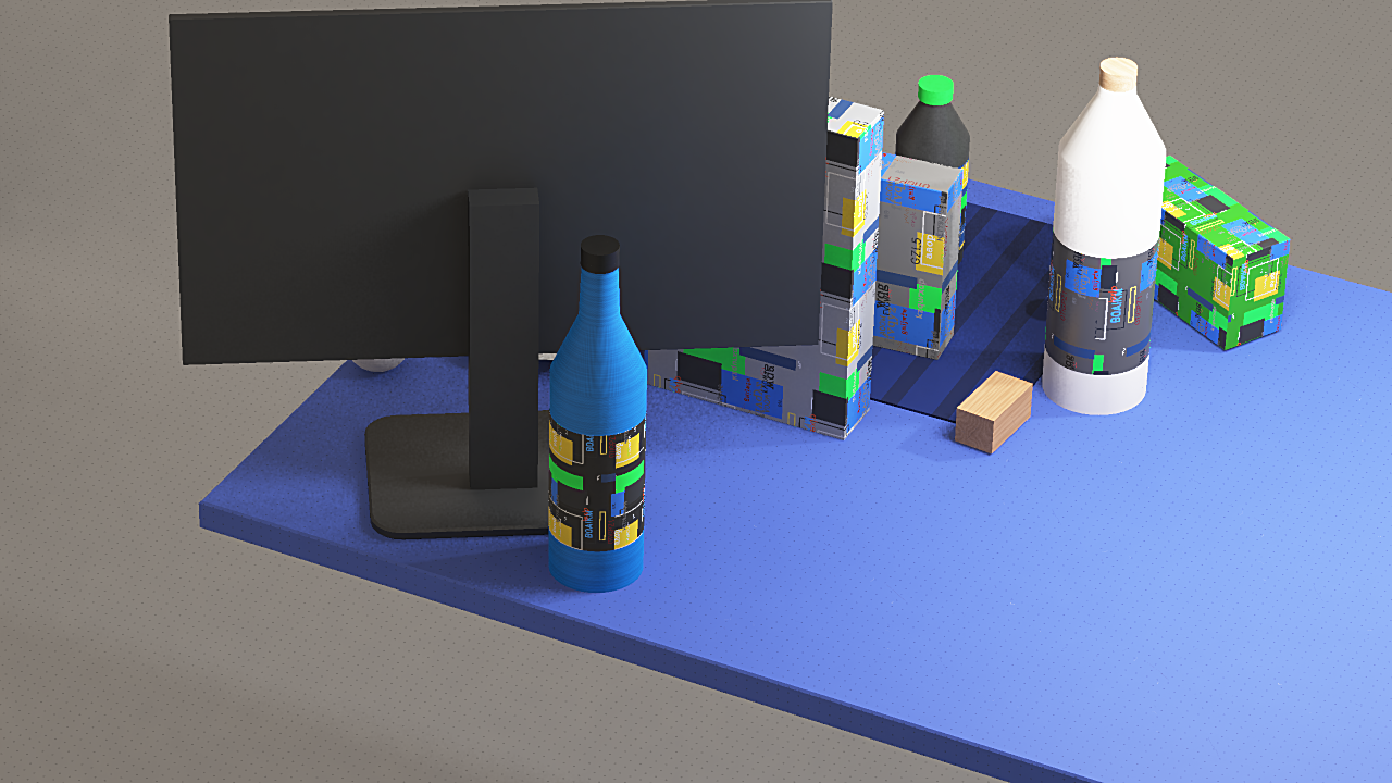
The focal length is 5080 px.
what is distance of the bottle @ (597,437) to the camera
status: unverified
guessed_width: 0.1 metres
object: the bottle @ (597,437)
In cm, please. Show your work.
True span ≈ 7.5 cm
Edge pixels: (549, 413), (645, 414)
Span in the image = √((645 − 549)² + (414 − 413)²) = 96 px
Depth = focal length × true span / span in the image = 5080 × 7.5 / 96 = 396.9 cm
